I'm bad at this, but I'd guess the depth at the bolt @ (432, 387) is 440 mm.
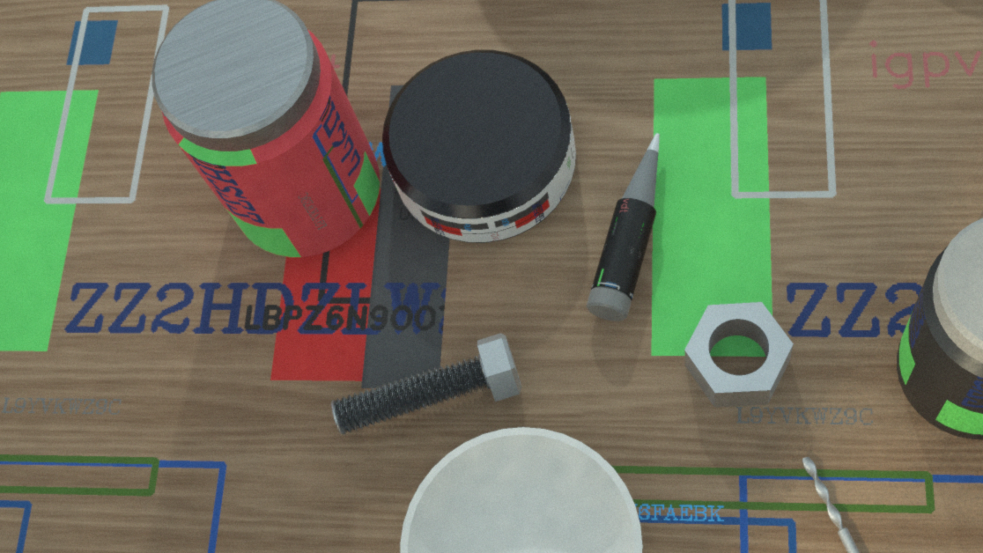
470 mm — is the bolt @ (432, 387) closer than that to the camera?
no
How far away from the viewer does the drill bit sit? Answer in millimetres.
539
